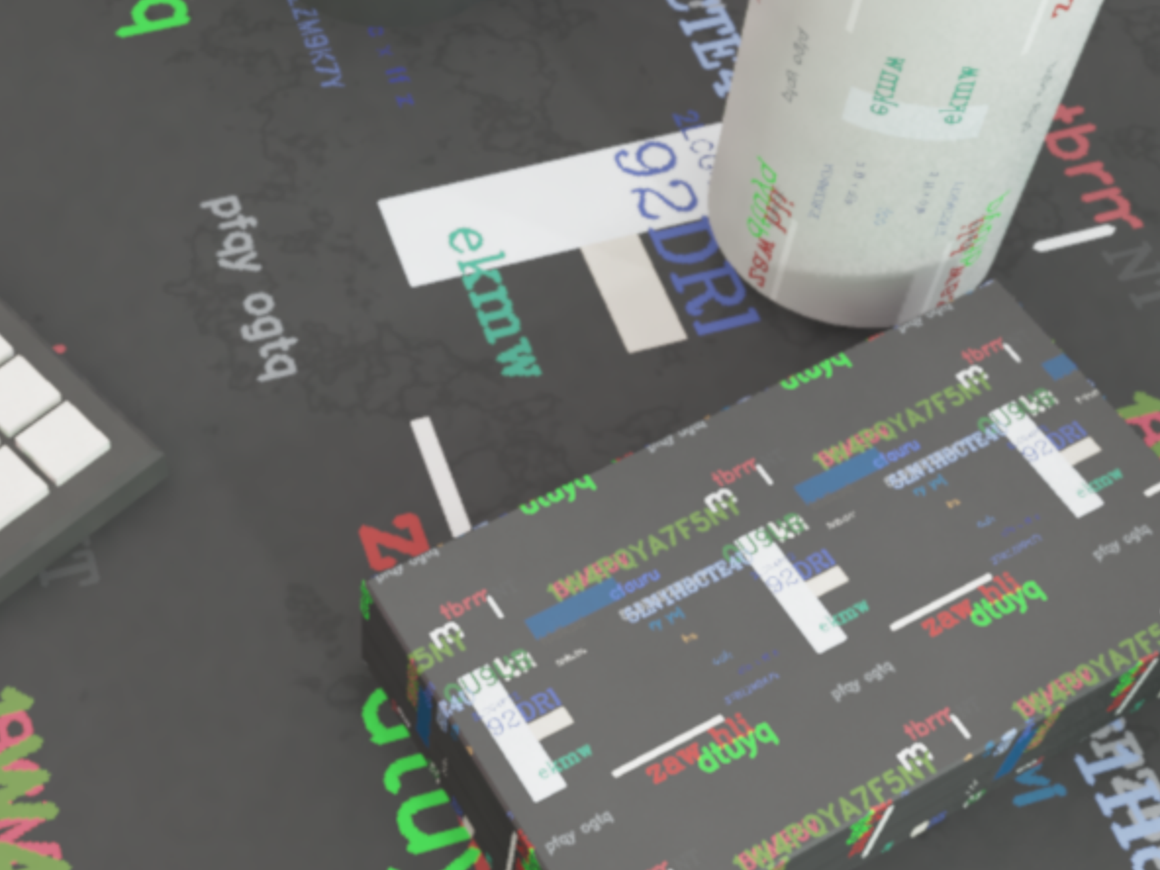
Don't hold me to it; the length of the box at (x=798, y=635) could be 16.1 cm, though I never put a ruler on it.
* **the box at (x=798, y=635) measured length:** 18 cm
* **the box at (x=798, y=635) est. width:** 10.3 cm
